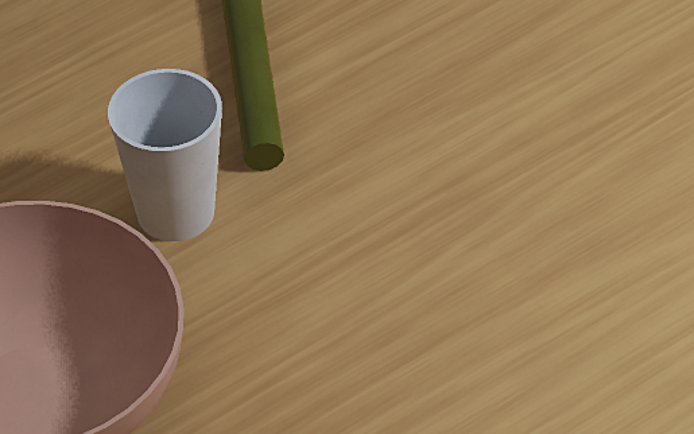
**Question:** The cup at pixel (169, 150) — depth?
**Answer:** 1.85 m from the camera.

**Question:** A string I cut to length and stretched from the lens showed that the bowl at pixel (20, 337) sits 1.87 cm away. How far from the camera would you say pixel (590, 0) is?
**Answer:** Its depth is about 2.06 m.

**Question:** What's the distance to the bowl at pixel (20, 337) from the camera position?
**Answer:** It looks closer to 1.87 m, so I'd double-check that 1.87 cm.

